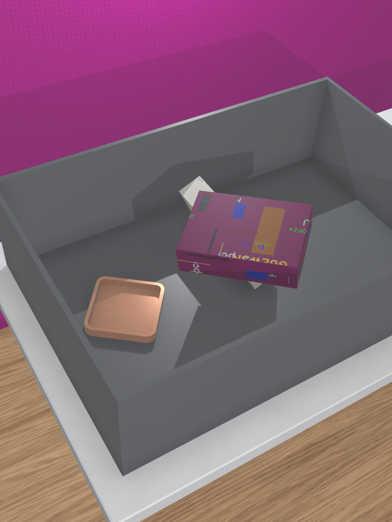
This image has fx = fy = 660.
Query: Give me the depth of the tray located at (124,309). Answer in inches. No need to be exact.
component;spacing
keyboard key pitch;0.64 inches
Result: The distance between the lens and the tray located at (124,309) is 38 inches.
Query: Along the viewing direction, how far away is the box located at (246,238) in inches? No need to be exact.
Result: Seen from the camera, the box located at (246,238) lies at a depth of 35 inches.
